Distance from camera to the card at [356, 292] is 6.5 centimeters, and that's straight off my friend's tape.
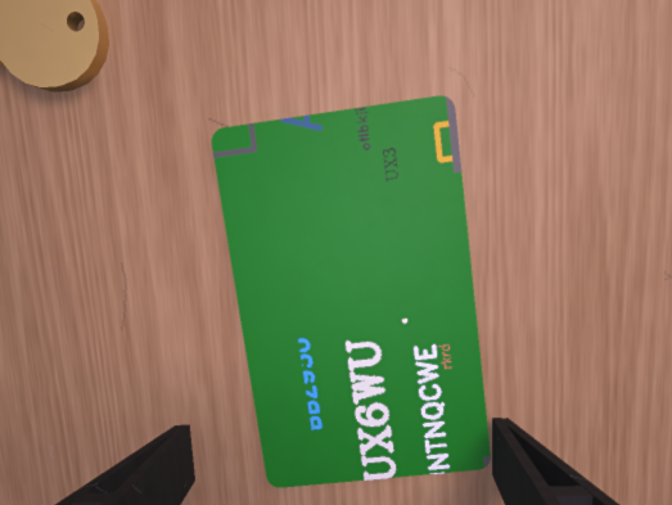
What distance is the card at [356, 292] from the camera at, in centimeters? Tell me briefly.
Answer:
The depth of the card at [356, 292] is 6.5 centimeters.
